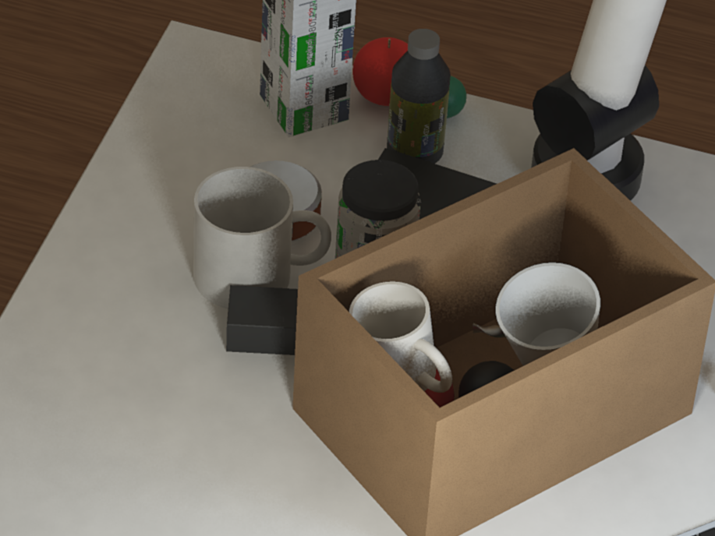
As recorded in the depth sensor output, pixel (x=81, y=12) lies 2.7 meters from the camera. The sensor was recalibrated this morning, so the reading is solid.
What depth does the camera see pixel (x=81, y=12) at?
2.7 meters

